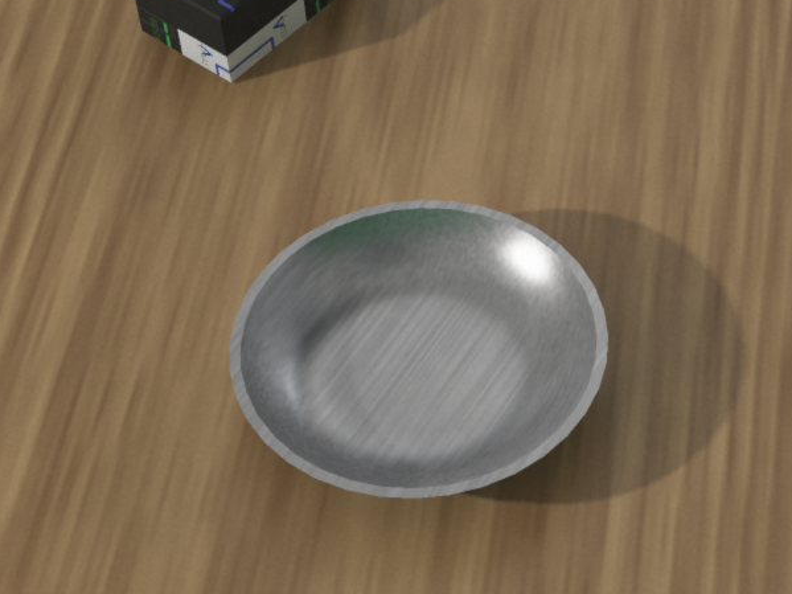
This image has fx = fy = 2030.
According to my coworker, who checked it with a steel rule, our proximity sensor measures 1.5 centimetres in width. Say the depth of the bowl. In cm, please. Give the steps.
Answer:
Physical size ≈ 9.9 cm
Edges: (231, 366), (606, 332)
Apparent size = √((606 - 231)² + (366 - 332)²) = 377 px
Distance = focal length × physical size / apparent size = 2030 × 9.9 / 377 = 53.3 cm
